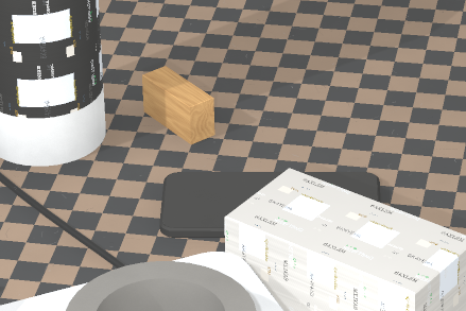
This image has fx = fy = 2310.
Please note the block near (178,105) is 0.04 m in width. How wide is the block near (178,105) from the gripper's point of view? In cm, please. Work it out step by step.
Actual size = 4.0 cm, as given
So the width is 4.0 cm.
